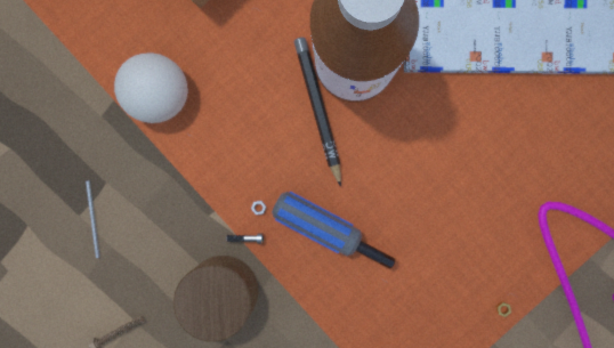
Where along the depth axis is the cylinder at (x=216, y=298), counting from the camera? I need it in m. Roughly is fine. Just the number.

0.38

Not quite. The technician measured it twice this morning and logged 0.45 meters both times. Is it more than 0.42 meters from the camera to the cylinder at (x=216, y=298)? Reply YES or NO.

YES.

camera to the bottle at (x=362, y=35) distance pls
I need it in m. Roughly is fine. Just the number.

0.31

